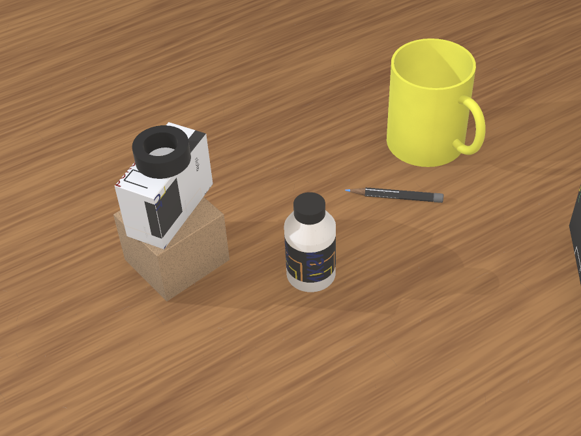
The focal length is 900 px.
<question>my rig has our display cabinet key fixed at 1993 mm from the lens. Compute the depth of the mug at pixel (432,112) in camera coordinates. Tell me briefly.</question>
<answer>Close to 954 mm.</answer>
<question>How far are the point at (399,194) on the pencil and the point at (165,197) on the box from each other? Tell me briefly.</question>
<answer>roughly 279 mm</answer>
